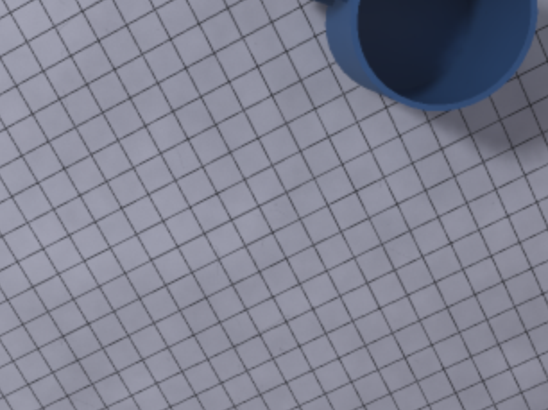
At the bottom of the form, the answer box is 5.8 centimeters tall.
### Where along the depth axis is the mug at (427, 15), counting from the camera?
40.9 centimeters.

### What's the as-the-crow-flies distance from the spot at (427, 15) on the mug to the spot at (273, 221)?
15 centimeters.

